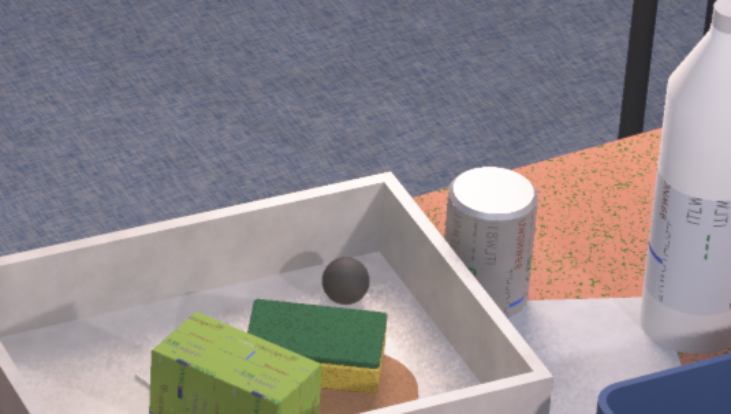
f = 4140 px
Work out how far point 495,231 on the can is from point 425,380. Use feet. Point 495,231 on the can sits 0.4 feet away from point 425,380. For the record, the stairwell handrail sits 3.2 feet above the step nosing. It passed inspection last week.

0.4

